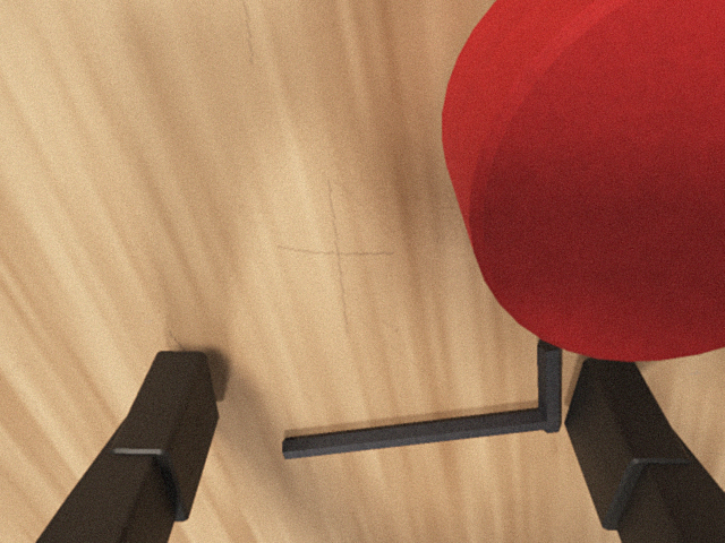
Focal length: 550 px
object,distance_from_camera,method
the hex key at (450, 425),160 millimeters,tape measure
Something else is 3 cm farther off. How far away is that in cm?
19 cm
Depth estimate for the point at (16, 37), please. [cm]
10.9 cm
